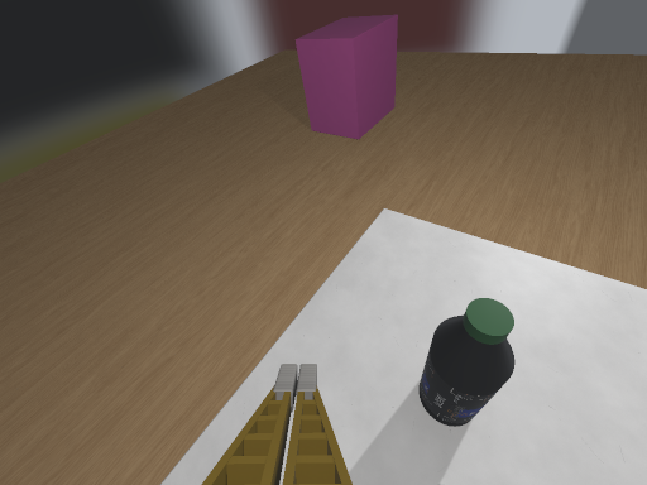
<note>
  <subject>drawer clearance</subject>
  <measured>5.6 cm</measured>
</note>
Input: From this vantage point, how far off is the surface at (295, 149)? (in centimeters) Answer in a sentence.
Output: I'd say 261.9 cm.
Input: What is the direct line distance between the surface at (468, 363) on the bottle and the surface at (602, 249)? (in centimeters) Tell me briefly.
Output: ~176.9 cm
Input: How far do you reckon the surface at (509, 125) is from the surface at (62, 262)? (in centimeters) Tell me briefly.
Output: Looks like 355.5 cm.
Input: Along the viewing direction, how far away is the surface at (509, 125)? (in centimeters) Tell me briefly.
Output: Maybe 236.7 cm.
